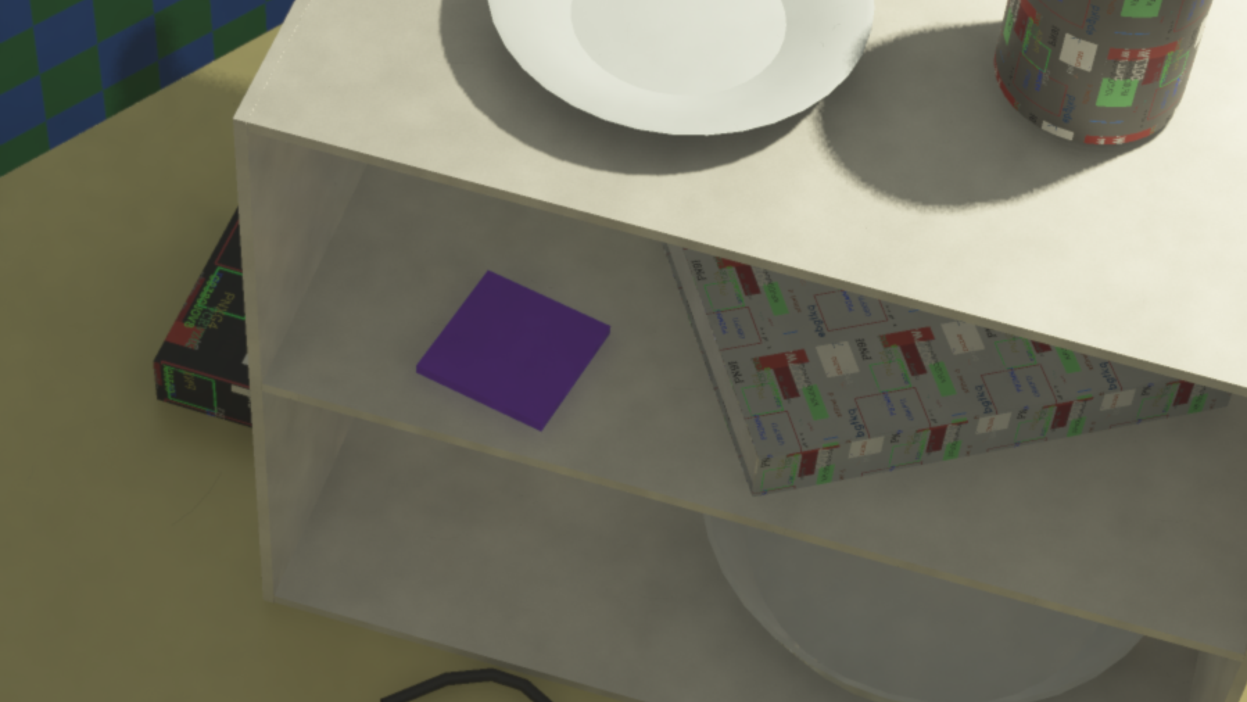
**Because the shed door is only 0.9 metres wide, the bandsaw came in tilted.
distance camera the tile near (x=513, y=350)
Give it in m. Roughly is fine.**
About 1.3 metres

